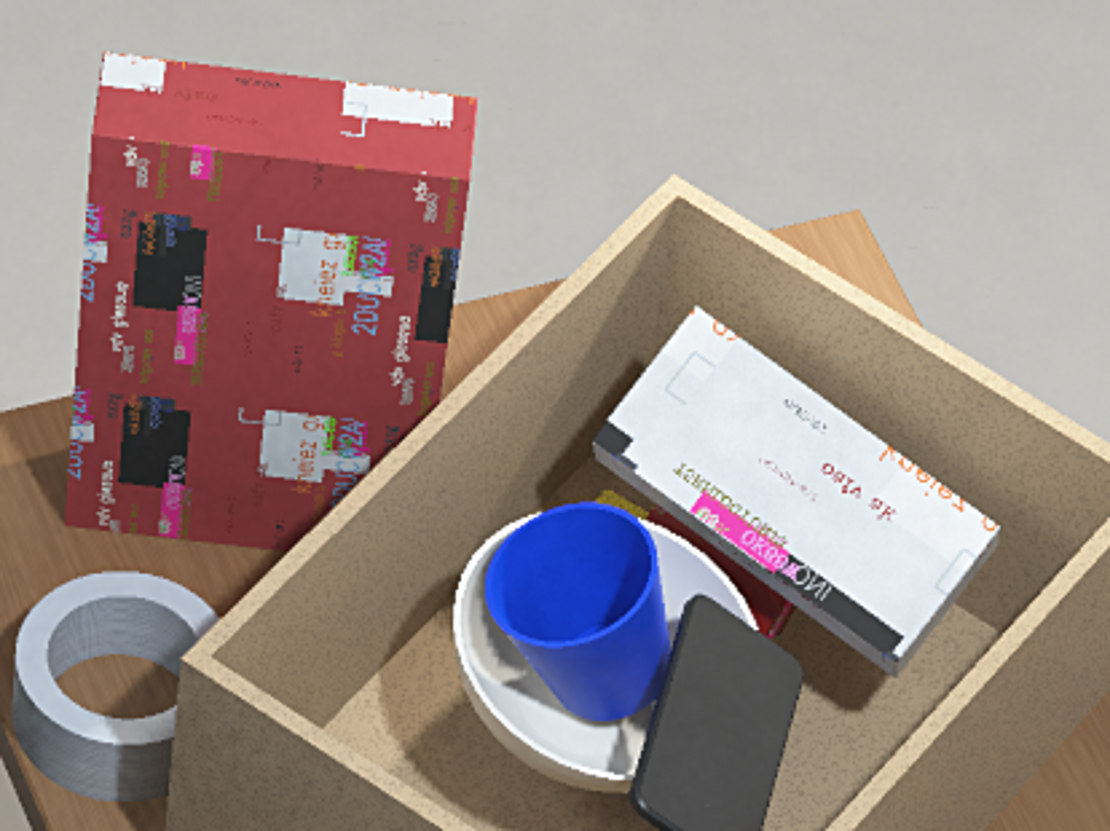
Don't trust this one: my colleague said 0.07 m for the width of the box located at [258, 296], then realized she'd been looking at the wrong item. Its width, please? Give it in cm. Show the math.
Distance ≈ 326.2 cm
Edges: (81, 288), (445, 333)
Apparent size = √((445 − 81)² + (333 − 288)²) = 367 px
Focal length ≈ 6730 px
True size = distance × apparent size ÷ focal length = 326.2 × 367 ÷ 6730 = 17.8 cm
